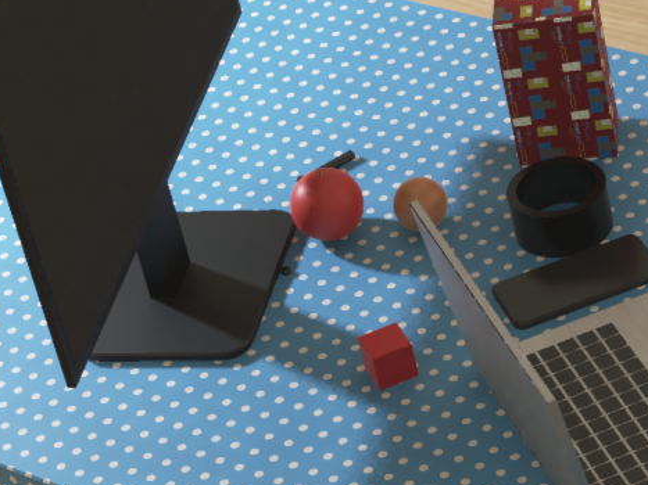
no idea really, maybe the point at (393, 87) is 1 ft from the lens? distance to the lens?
10.3 ft.
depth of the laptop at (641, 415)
8.7 ft.
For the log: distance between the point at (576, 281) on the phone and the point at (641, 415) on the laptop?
0.7 ft.
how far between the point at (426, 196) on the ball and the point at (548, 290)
0.5 ft.
